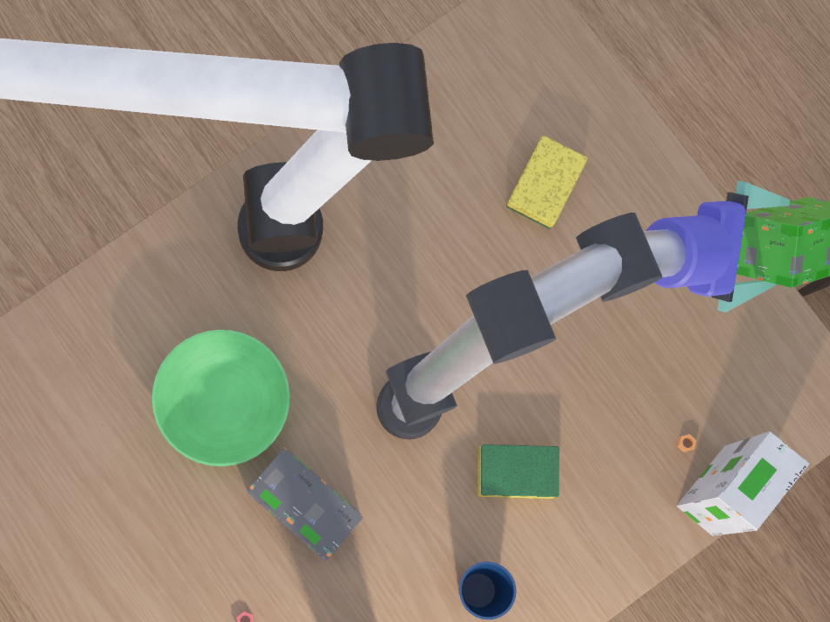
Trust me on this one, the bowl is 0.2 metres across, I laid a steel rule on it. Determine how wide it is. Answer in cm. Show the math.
Physical size = 20.0 cm (from the question)
So the width is 20.0 cm.
